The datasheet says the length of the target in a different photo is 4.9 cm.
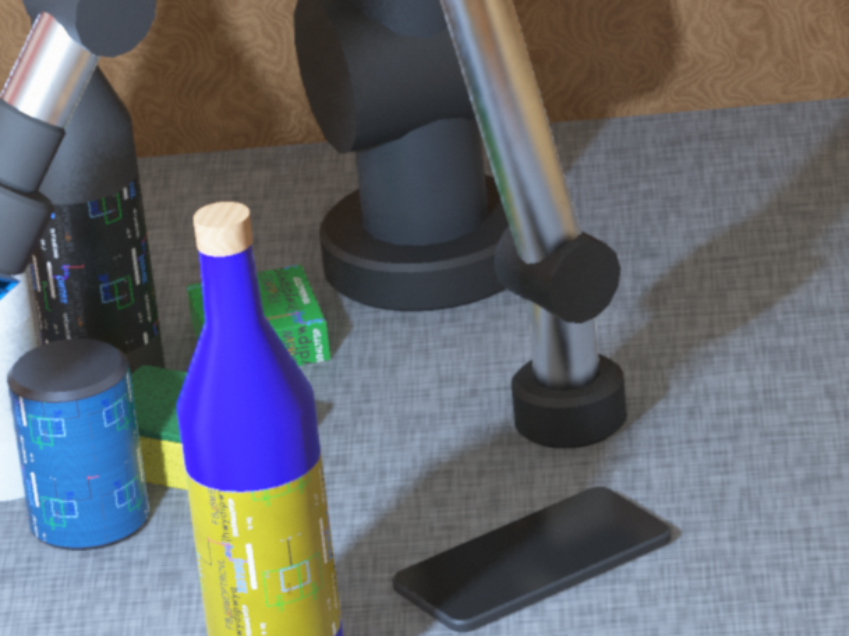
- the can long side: 13 cm
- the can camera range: 282 cm
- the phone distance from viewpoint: 276 cm
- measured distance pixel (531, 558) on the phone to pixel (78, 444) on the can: 28 cm
